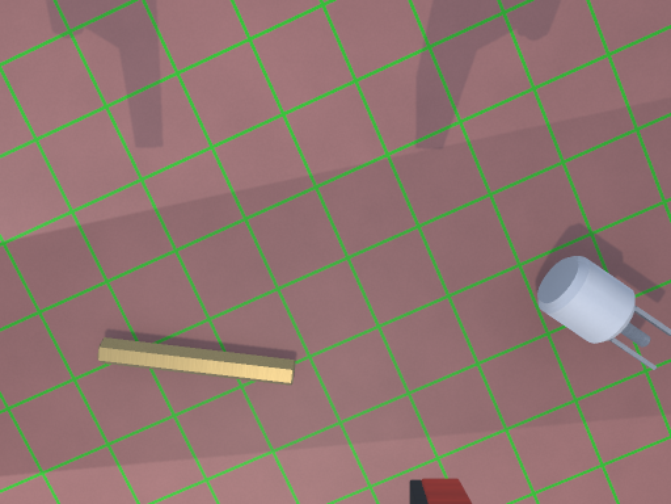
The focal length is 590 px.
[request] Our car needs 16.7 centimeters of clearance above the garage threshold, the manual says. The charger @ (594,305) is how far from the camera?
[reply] 18.9 centimeters.
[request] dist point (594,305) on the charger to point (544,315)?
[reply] 2.9 centimeters.
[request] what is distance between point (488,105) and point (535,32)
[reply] 2.9 centimeters.
